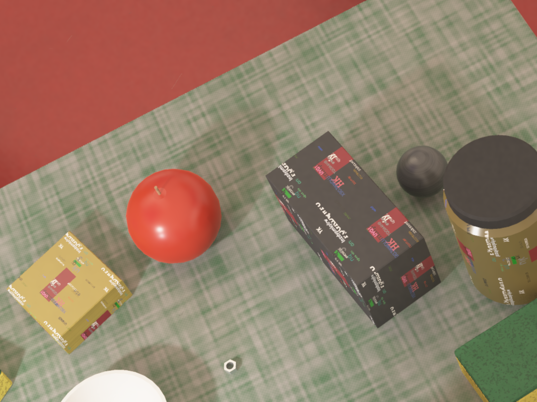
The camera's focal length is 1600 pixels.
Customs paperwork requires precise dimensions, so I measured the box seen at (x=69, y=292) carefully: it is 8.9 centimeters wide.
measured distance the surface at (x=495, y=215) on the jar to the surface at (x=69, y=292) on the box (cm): 46.5
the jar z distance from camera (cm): 136.9
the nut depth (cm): 155.3
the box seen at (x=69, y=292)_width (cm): 8.9
